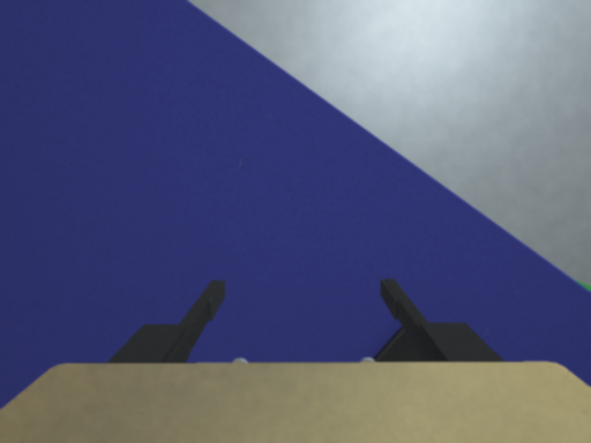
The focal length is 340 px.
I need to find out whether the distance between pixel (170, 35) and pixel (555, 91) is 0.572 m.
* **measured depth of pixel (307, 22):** 1.057 m.
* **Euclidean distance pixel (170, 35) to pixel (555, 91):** 1.275 m.
